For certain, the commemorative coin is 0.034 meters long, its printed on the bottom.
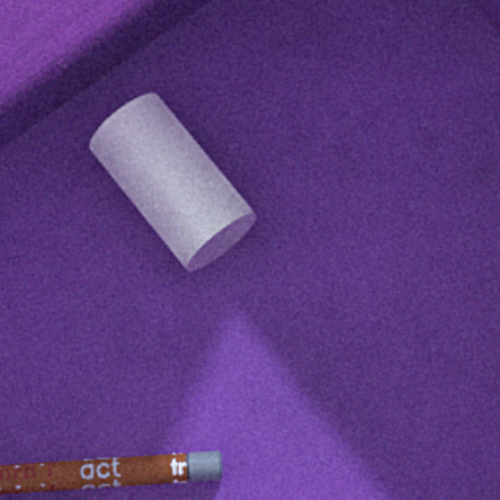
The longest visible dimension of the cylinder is 0.059 meters.
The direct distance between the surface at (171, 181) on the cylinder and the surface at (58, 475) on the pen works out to 0.102 meters.
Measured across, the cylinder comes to 0.028 meters.
